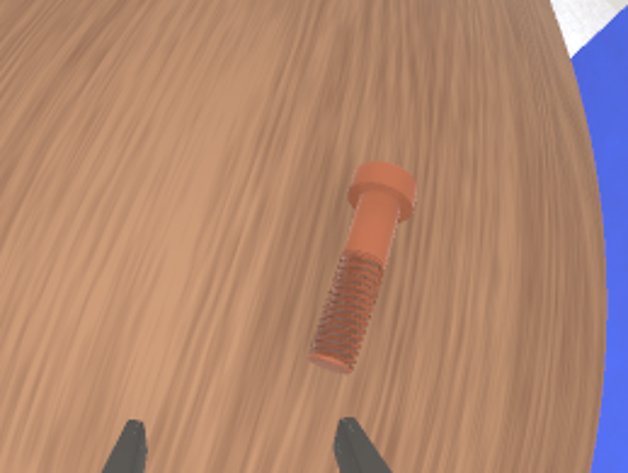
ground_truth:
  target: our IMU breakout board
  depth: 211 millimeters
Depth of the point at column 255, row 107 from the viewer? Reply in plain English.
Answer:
Estimated at 213 millimeters.
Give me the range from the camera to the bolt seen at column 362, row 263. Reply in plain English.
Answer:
Approximately 173 millimeters.
